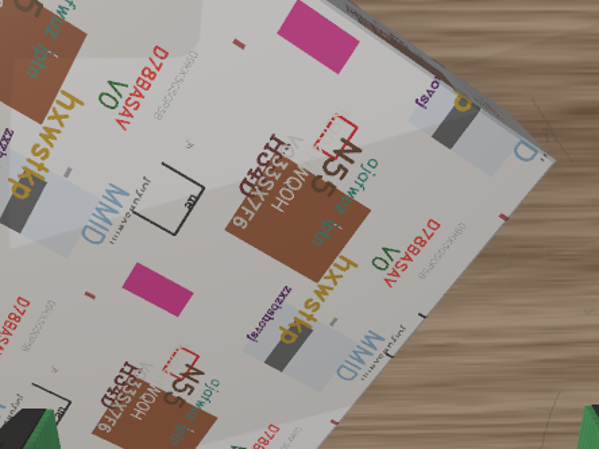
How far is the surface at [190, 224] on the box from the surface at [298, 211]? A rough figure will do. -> ~3 centimeters
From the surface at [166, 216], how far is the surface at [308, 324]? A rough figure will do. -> ~5 centimeters
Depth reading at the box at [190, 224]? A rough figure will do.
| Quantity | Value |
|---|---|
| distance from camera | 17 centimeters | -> 17 centimeters
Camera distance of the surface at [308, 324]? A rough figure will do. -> ~18 centimeters
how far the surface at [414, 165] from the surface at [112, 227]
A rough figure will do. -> ~8 centimeters
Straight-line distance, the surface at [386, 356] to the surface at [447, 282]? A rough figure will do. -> ~3 centimeters
